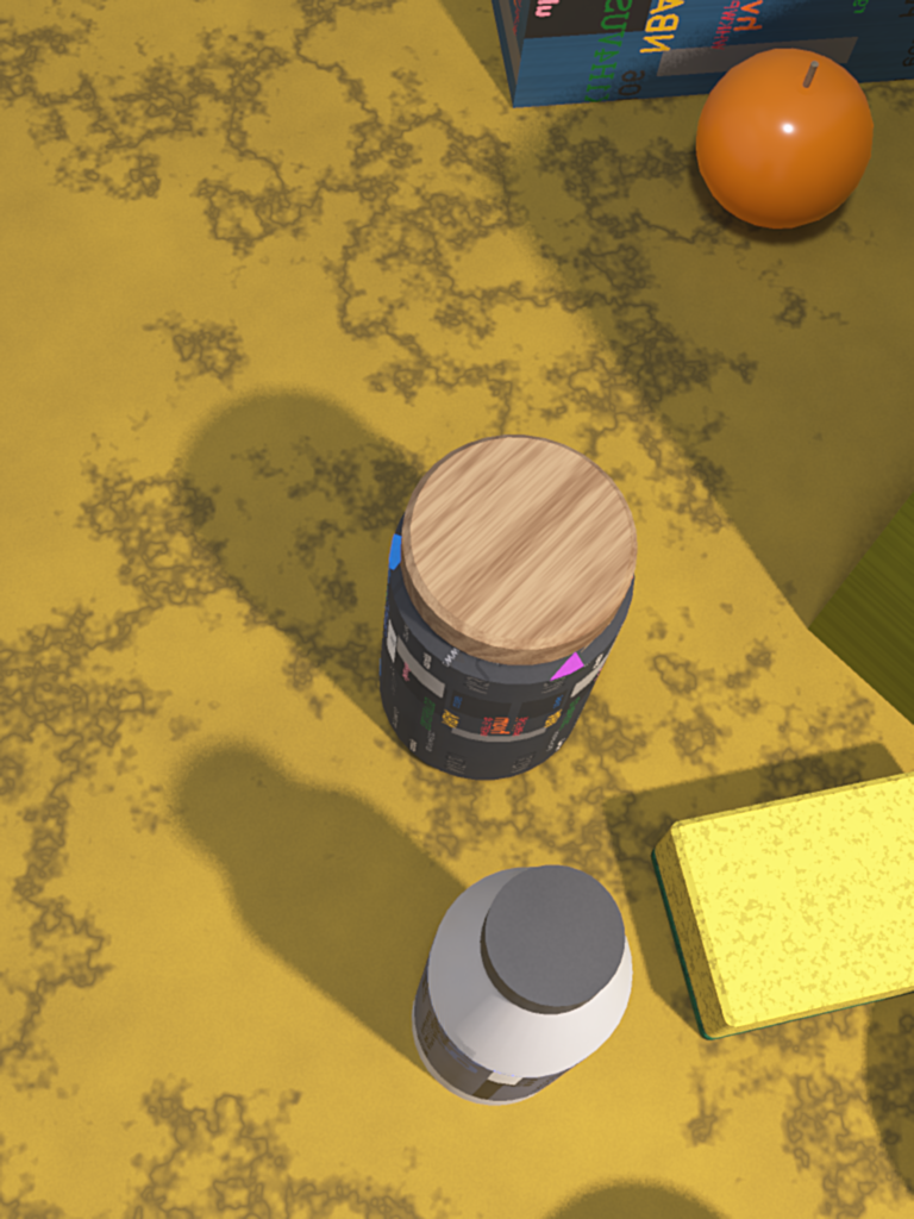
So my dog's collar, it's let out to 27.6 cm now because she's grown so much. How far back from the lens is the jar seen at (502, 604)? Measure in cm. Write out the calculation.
Real size ≈ 6.2 cm
Edge pixels: (385, 596), (623, 619)
Size in the image = √((623 − 385)² + (619 − 596)²) = 239 px
Focal length ≈ 1570 px
Distance from the camera = focal length × real size ÷ size in the image = 1570 × 6.2 ÷ 239 = 40.7 cm
